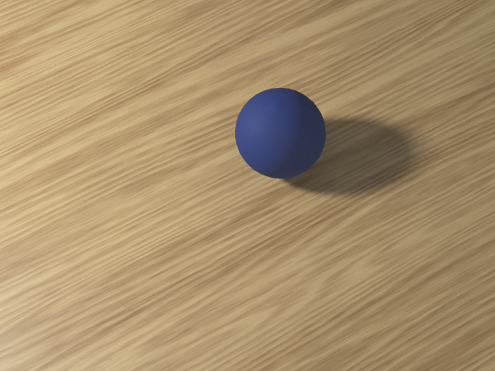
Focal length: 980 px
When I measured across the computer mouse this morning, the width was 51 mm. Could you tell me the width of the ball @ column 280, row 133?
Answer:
Approximately 41 mm.
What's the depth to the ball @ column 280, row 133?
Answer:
Approximately 444 mm.
